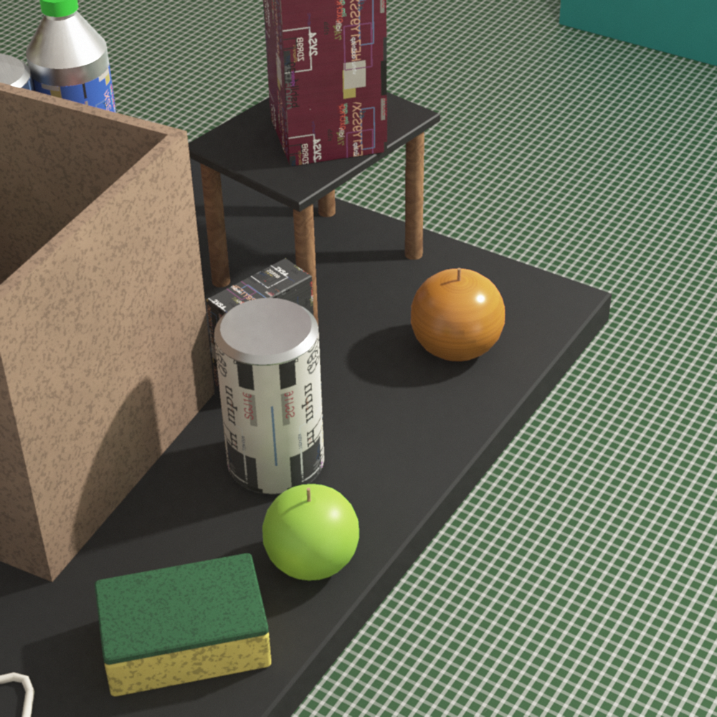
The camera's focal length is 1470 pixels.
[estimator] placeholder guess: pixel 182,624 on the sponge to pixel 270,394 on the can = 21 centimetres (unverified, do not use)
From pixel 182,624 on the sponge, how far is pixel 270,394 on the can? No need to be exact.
16 centimetres

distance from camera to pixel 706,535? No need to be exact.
209 centimetres

